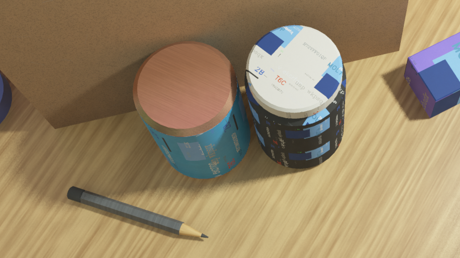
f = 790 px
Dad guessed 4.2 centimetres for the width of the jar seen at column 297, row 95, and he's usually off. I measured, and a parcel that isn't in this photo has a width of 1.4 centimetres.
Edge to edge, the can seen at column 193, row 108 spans 6.9 centimetres.
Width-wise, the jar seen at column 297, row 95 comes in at 6.9 centimetres.
